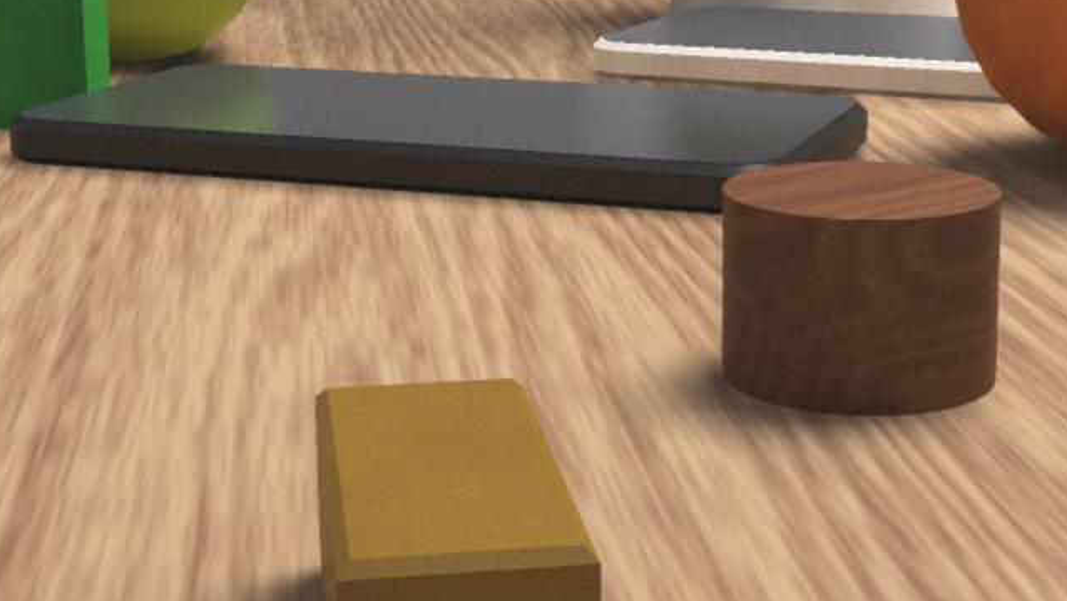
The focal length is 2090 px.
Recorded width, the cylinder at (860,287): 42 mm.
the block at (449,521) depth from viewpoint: 211 mm
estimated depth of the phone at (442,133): 485 mm
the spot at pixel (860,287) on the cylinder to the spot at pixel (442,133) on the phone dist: 189 mm
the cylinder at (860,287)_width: 42 mm
